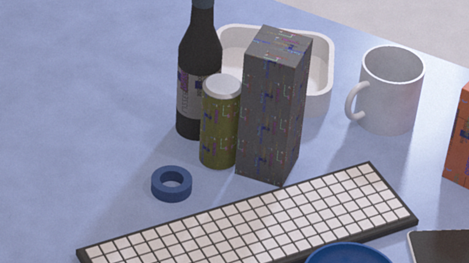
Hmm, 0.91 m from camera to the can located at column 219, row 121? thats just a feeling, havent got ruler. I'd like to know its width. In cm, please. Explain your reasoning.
Distance ≈ 172.4 cm
Edge pixels: (200, 120), (238, 123)
Apparent span = √((238 - 200)² + (123 - 120)²) = 38 px
Focal length ≈ 1300 px
True span = distance · apparent span / focal length = 172.4 · 38 / 1300 = 5.0 cm
